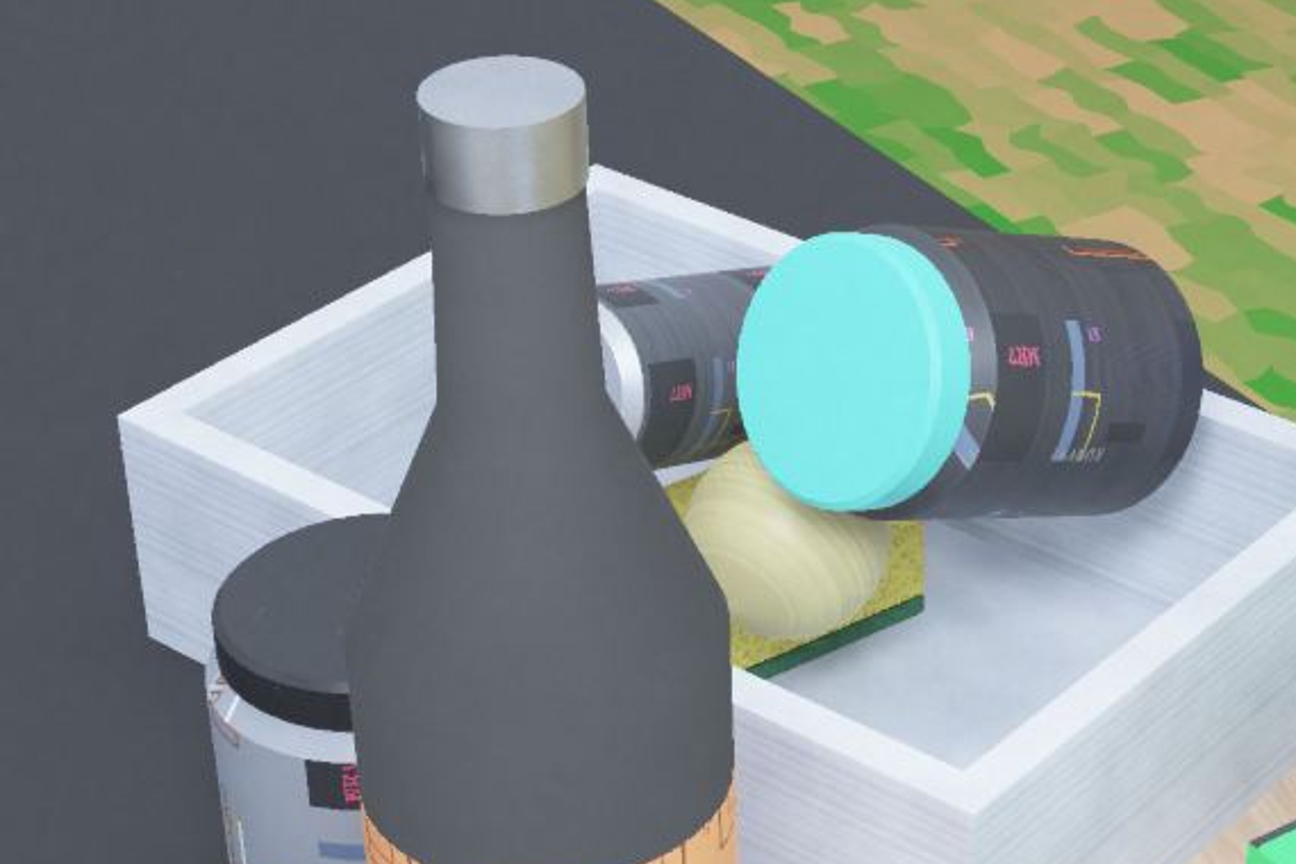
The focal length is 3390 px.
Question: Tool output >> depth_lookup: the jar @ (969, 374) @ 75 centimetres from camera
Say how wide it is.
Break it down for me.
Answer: Depth ≈ 75.0 cm (from the question)
Edges: (969, 230), (969, 517)
Span in the image = 517 − 230 = 287 px
Physical span = depth × span in the image / focal length = 75.0 × 287 / 3390 = 6.3 cm
